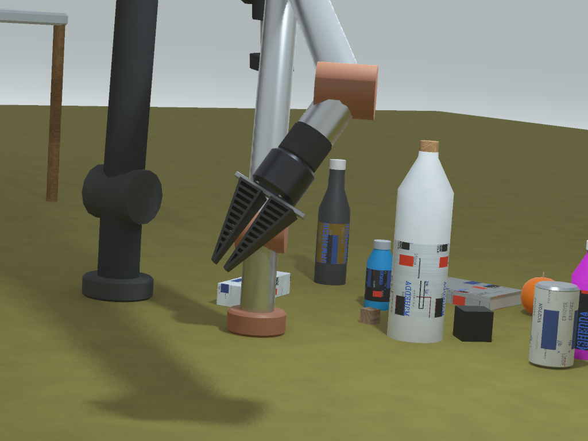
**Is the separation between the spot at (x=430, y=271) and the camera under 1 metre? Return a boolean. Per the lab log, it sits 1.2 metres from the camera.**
false

